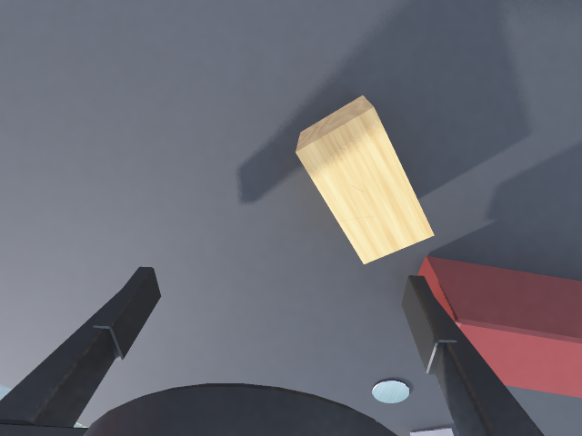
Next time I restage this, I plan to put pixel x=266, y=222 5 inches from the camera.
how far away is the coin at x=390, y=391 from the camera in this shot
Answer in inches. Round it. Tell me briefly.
It's roughly 8 inches from the lens.
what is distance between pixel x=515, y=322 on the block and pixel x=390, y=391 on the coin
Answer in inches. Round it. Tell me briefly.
4 inches
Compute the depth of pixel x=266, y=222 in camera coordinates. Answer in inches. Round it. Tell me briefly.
Maybe 6 inches.
